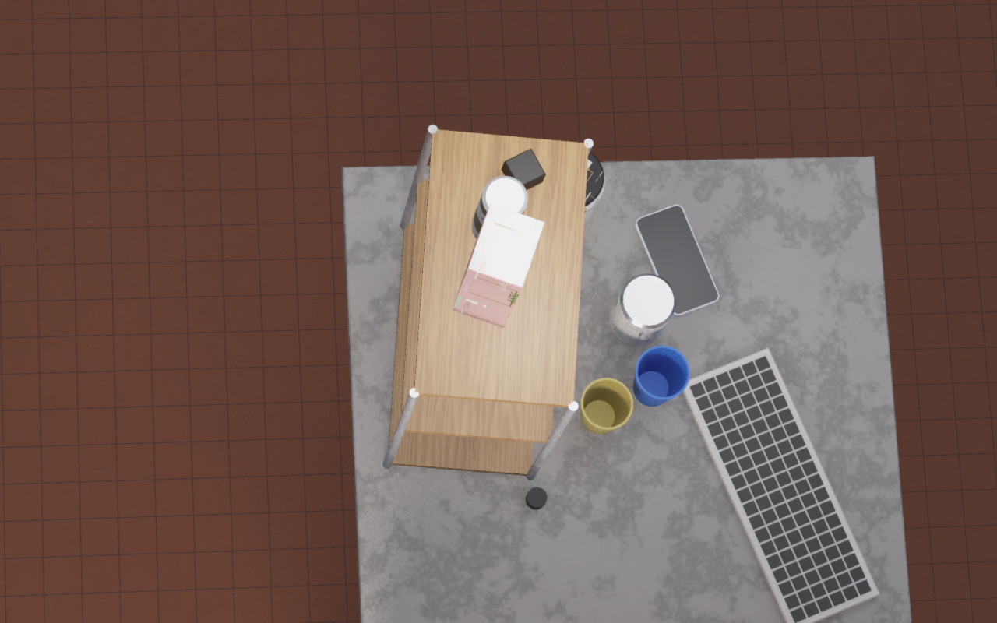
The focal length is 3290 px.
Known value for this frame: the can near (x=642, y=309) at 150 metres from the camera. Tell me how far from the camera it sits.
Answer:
Roughly 4.26 metres. The 150 metres figure must have the wrong number or unit.
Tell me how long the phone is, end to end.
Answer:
0.14 metres
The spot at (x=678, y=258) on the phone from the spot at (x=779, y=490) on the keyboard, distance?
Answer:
0.34 metres
